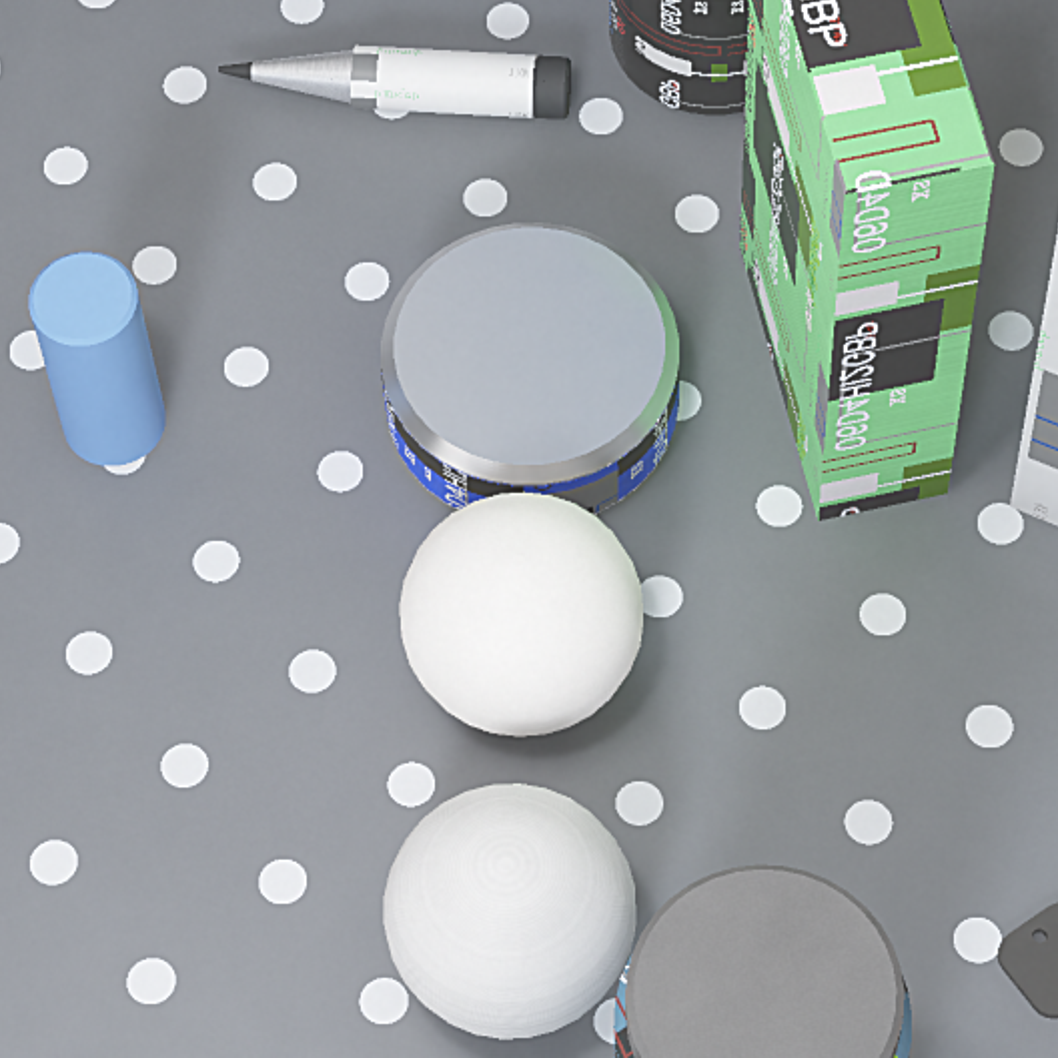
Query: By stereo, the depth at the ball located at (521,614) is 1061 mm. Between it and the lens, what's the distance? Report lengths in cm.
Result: 106.1 centimeters
